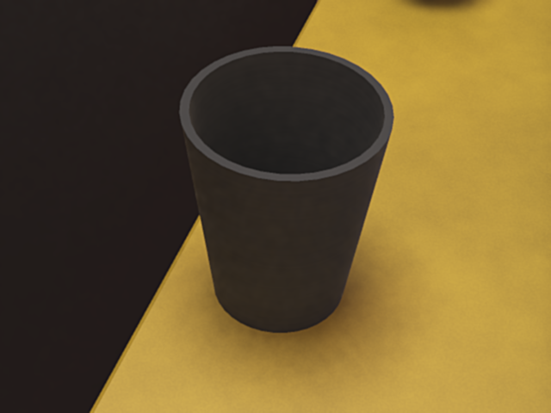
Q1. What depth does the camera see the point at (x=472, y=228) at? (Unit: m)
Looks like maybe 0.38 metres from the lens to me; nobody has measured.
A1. About 0.45 metres from the camera.

